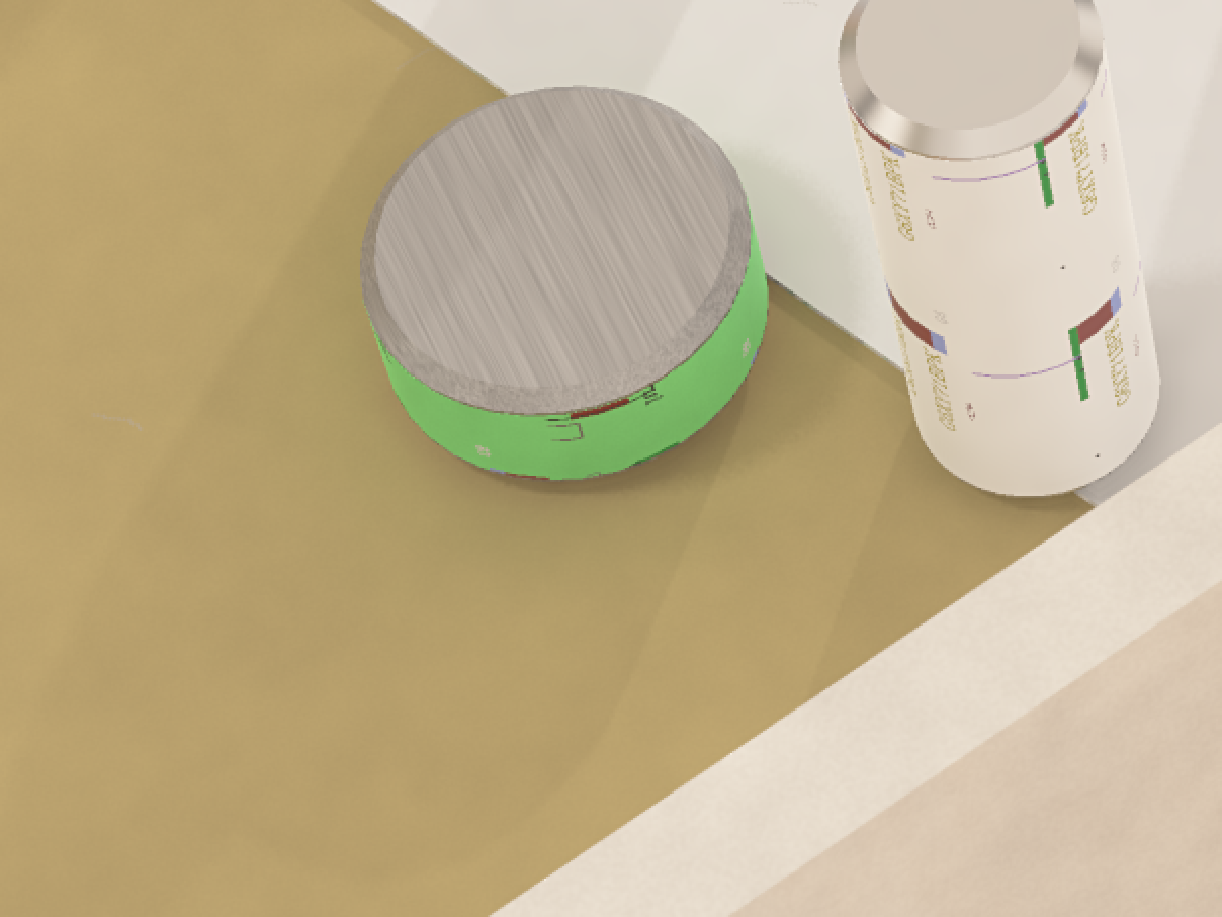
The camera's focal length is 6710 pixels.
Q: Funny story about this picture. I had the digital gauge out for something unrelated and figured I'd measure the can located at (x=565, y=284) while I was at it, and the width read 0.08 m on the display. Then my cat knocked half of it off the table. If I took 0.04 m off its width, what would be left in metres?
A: It works out to 0.04 m.
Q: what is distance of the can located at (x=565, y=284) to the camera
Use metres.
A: It's 1.37 m away.
